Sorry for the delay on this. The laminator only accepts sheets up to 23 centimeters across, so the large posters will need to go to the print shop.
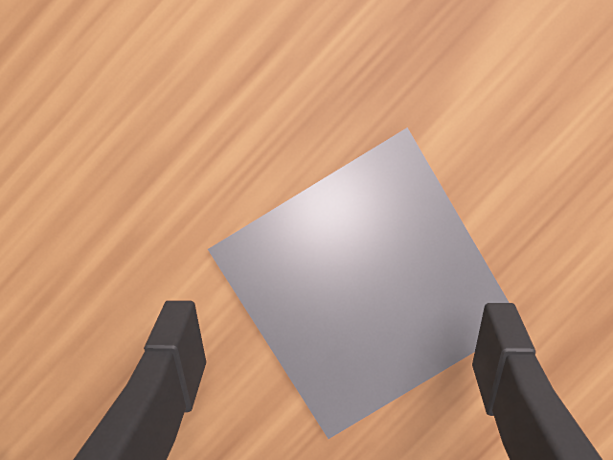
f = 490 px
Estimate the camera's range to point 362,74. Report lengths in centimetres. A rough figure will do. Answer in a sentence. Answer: Point 362,74 is at a depth of 15 centimeters.
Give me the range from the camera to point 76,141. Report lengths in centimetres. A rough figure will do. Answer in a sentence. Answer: Measured from the camera, point 76,141 is 16 centimeters away.
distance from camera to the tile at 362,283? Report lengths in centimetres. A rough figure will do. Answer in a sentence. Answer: The tile at 362,283 sits 16 centimeters from the camera.
